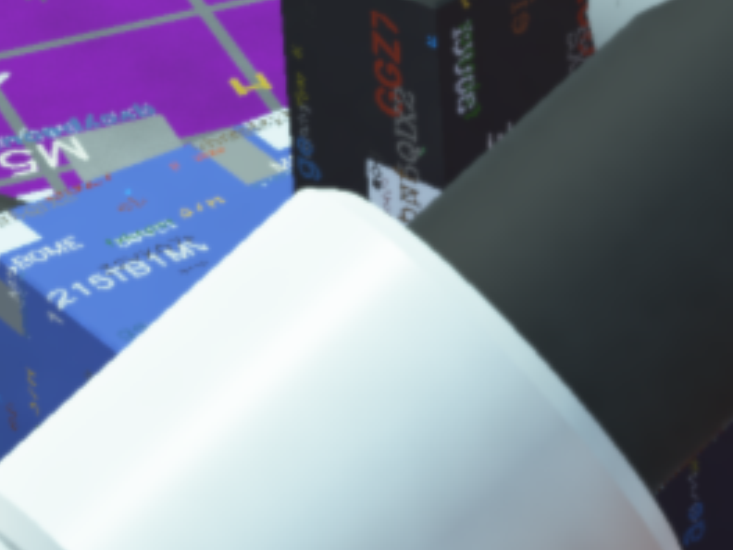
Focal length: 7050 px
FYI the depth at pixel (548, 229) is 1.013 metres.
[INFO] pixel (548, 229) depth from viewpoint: 1.013 metres
